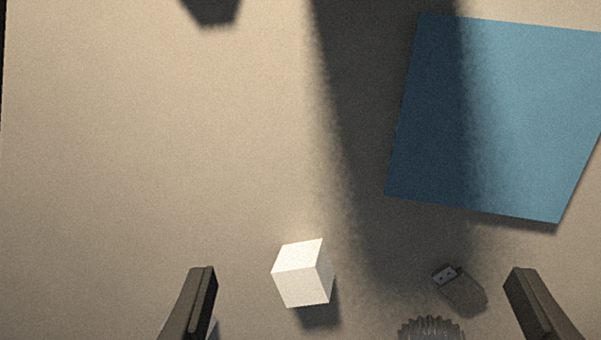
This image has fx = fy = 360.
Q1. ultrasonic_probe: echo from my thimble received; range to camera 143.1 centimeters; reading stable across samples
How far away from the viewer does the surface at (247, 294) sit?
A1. about 27.5 centimeters

